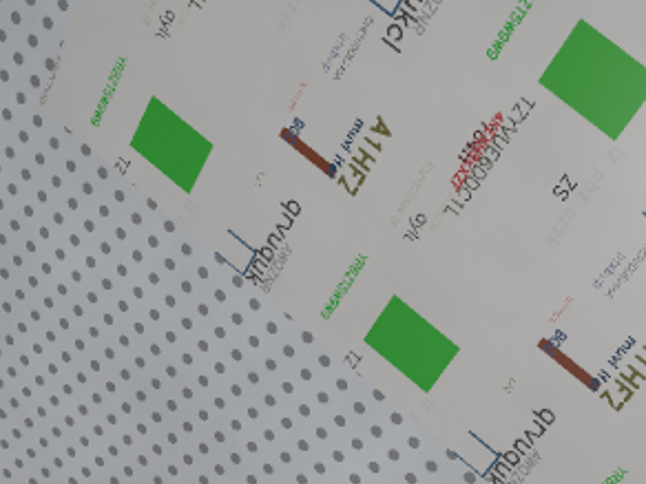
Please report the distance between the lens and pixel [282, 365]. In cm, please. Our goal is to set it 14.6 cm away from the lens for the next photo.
38 cm
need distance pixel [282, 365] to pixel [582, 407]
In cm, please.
10.3 cm
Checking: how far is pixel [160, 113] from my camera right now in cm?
37.5 cm
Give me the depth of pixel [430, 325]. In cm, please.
34.8 cm
